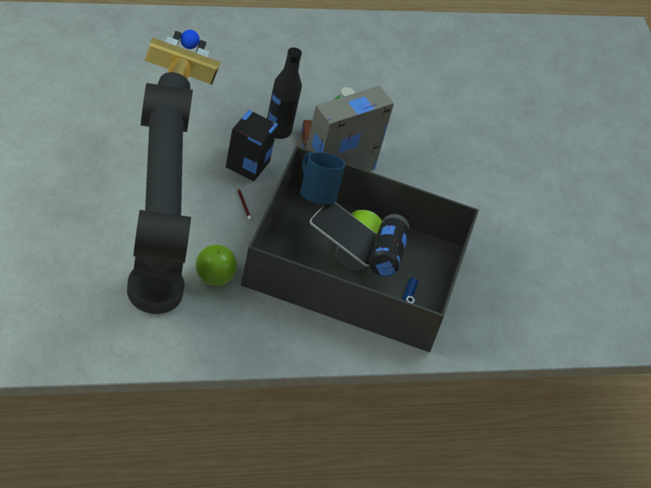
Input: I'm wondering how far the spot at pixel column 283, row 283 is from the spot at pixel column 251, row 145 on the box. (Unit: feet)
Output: Somewhere around 1.1 feet.
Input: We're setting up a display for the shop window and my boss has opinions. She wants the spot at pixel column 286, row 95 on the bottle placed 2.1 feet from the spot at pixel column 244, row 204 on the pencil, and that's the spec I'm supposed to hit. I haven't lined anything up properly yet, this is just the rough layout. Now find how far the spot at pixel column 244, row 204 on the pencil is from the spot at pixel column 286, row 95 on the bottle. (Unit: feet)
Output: I get 0.8 feet.
